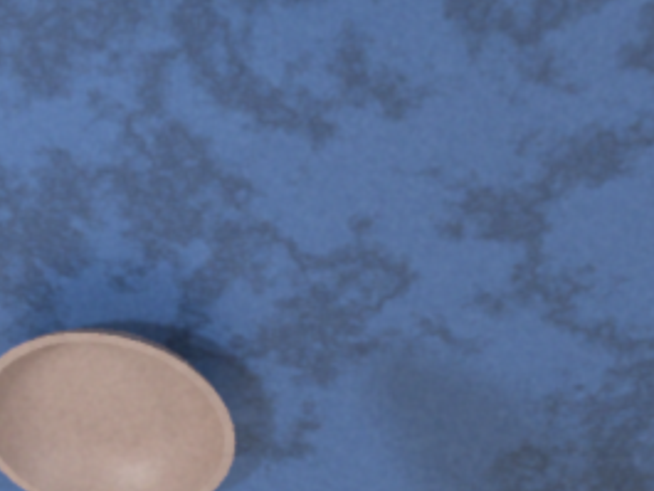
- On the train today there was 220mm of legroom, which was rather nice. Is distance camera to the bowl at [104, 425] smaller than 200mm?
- no
